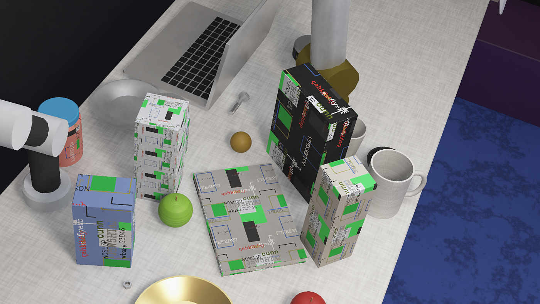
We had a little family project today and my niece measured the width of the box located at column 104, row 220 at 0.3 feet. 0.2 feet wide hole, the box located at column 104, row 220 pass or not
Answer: No
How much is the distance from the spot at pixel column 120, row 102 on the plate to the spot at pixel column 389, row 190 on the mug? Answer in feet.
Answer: 1.8 feet
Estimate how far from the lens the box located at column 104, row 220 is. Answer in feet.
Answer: 3.7 feet
